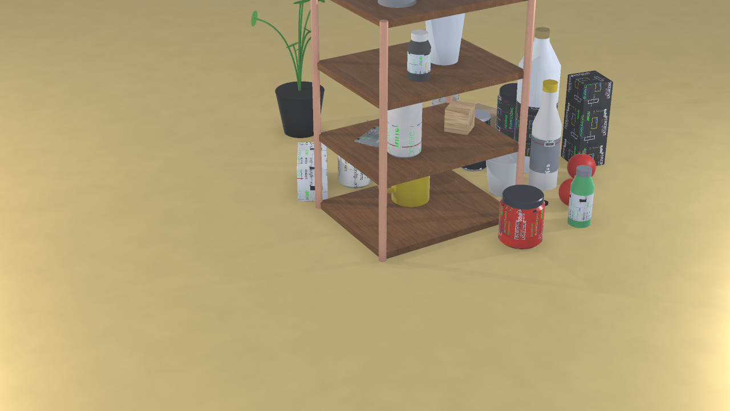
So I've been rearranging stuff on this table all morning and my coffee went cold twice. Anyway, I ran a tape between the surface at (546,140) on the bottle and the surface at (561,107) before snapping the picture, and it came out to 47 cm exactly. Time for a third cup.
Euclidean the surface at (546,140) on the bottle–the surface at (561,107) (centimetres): 47
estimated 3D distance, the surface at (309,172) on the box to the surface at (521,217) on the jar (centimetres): 45
